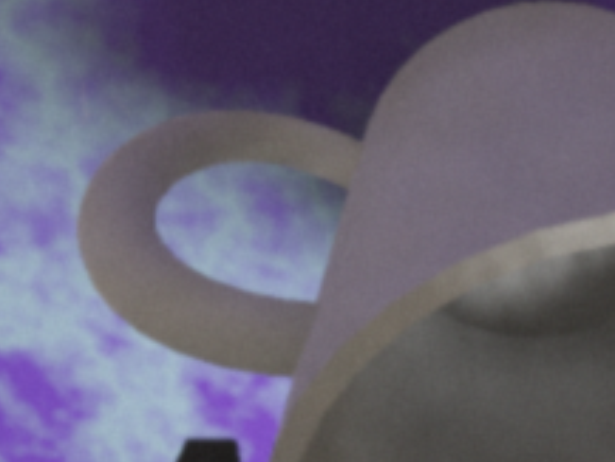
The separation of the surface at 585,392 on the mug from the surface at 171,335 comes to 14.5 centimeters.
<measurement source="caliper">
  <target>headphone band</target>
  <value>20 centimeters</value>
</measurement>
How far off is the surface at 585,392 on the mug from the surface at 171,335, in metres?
0.145 m

